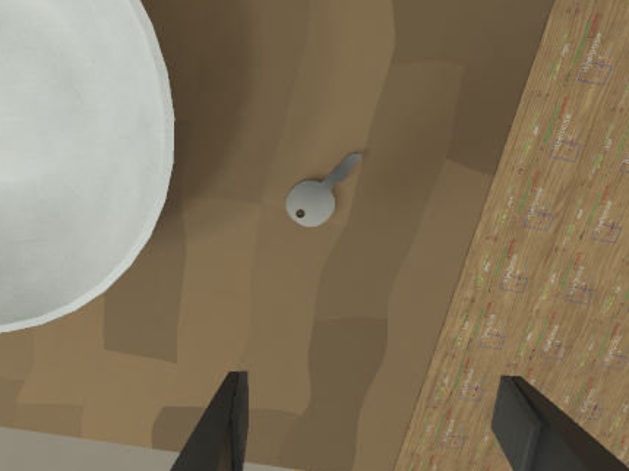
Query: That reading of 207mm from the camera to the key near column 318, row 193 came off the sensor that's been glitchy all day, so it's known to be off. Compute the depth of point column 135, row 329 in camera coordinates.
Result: 208mm
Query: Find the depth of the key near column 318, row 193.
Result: 182mm
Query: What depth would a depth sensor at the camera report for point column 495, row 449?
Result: 1332mm
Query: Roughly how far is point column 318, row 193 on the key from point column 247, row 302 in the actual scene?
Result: 62mm
